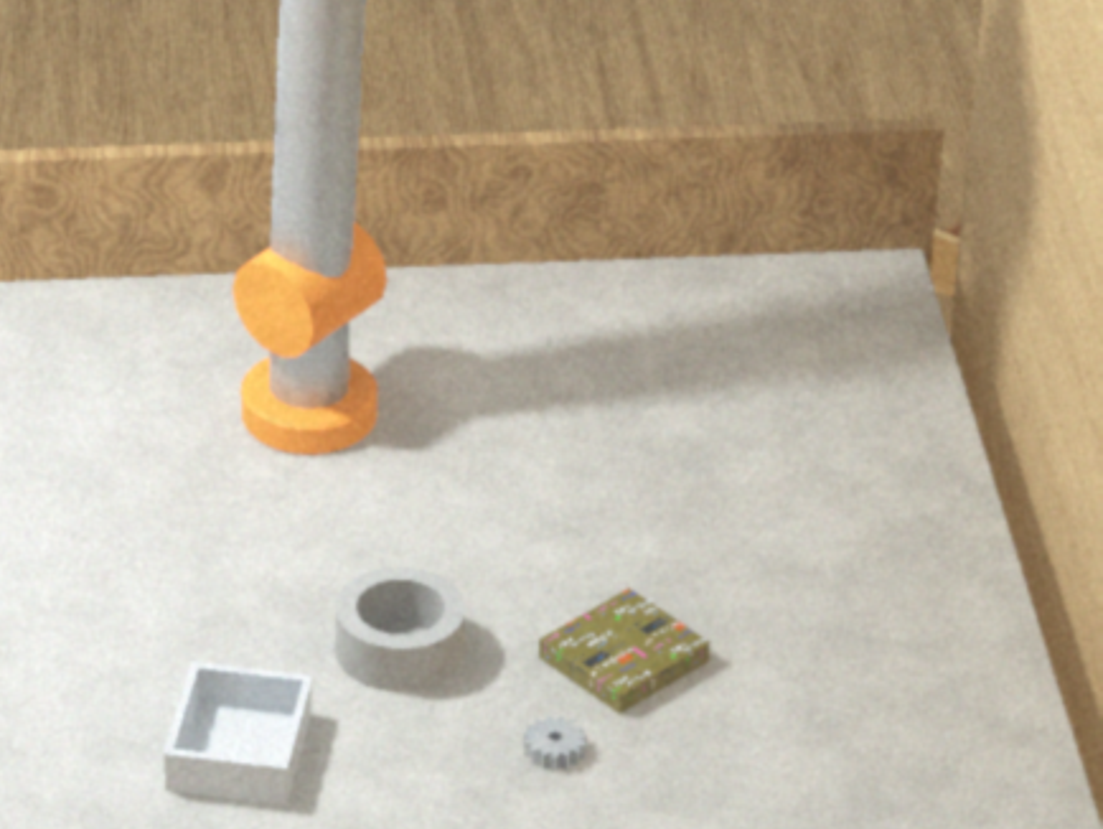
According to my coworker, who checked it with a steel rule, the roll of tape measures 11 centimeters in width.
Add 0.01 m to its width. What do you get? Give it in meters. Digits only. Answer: 0.12
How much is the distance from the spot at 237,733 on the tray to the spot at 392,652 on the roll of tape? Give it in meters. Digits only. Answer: 0.15
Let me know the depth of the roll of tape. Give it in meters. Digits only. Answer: 4.1
